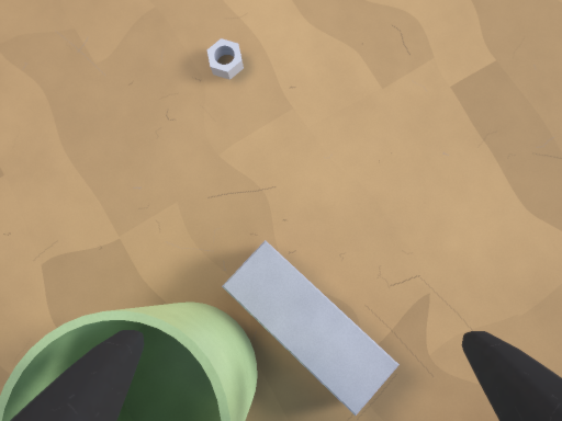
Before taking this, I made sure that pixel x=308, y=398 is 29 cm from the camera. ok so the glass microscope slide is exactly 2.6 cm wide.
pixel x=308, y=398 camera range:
29 cm
